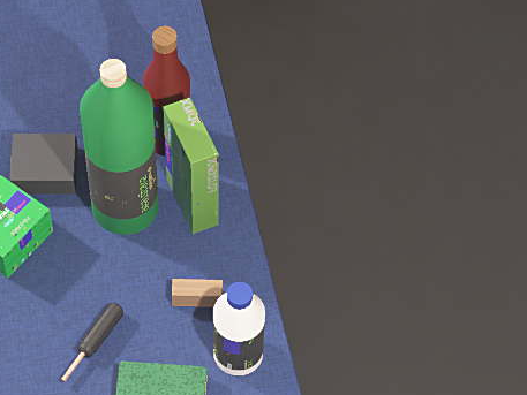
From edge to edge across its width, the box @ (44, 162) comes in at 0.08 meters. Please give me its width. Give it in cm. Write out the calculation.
True span ≈ 8.0 cm (as stated)
So the width is 8.0 cm.
